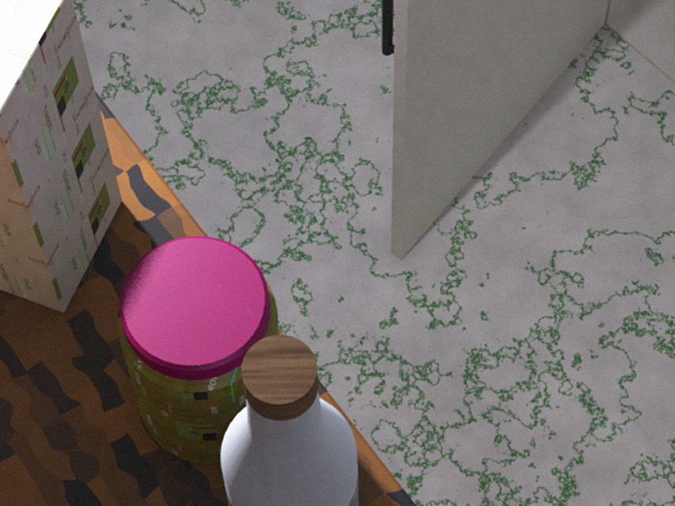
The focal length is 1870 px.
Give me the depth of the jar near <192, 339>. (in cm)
87
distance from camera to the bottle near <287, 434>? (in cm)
76.2
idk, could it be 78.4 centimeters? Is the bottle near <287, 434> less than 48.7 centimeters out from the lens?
No
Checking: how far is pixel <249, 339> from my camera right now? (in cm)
87
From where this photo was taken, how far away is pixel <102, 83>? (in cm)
220.1
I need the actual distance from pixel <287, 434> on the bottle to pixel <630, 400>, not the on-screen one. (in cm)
128.9
